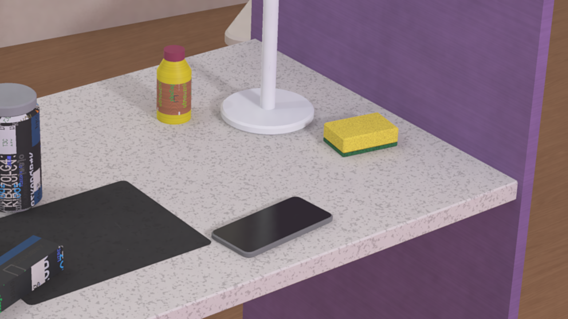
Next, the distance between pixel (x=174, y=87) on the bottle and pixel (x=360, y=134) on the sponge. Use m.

0.27 meters

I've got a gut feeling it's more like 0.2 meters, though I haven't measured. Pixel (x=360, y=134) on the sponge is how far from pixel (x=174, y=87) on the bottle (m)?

0.27 meters

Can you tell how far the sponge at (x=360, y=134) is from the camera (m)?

2.37 meters

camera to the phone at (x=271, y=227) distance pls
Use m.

2.18 meters

